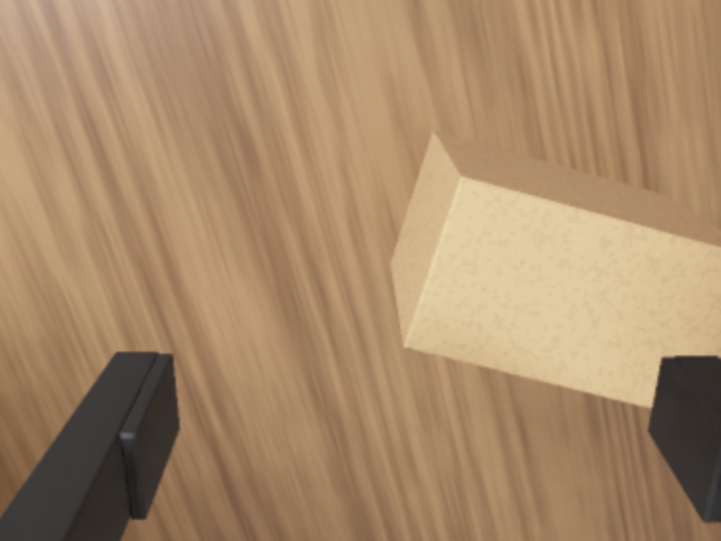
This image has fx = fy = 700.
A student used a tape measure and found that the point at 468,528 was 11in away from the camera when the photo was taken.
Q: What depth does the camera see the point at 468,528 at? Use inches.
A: 11
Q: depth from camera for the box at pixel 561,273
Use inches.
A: 6.8
